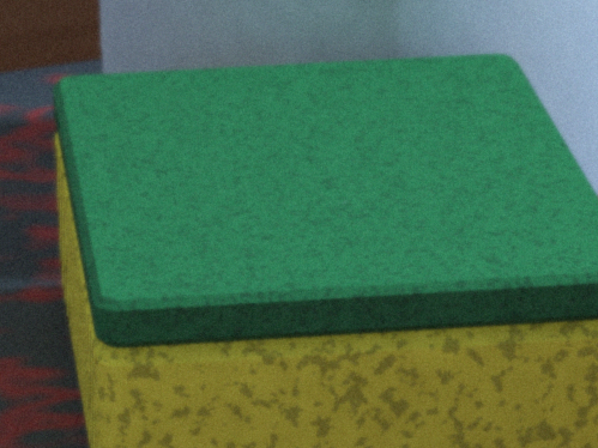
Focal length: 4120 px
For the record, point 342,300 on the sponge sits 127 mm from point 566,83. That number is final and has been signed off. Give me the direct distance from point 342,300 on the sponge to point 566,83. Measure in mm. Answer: 127 mm.
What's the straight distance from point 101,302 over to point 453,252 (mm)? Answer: 44 mm.
